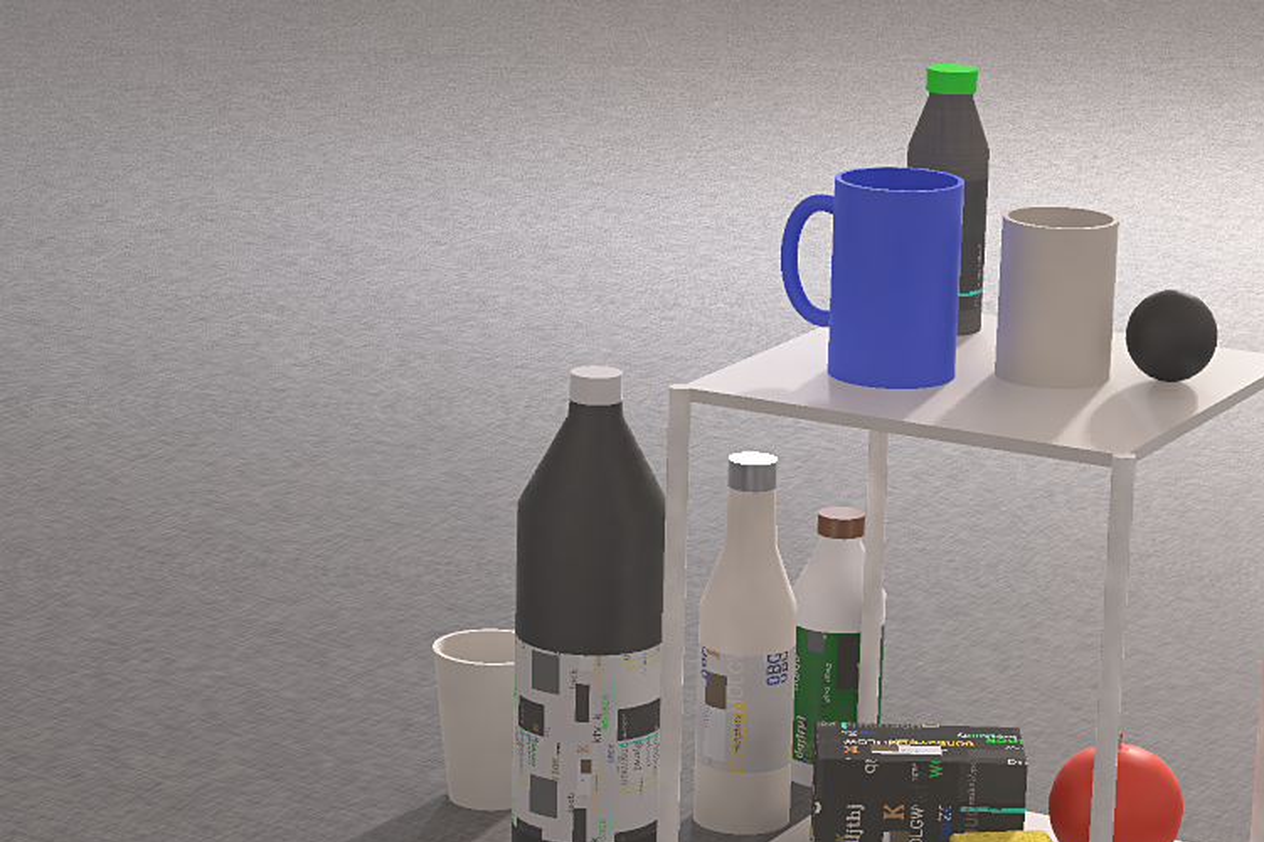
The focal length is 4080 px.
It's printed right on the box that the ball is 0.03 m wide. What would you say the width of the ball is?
0.03 m.
